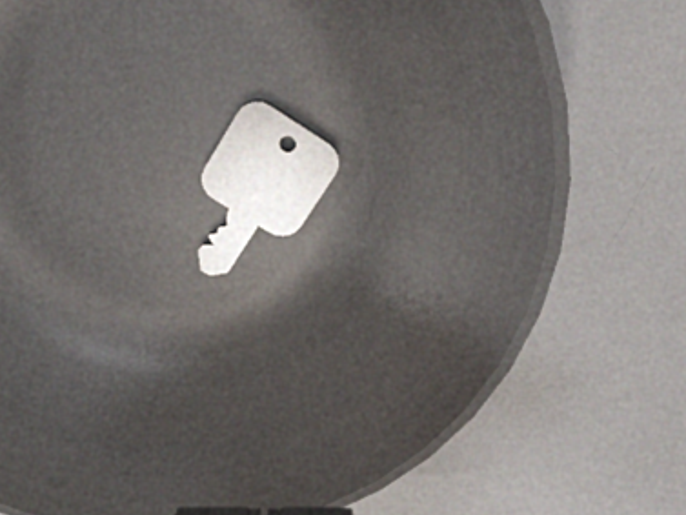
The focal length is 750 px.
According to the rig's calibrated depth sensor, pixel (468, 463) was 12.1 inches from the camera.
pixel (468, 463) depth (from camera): 12.1 inches
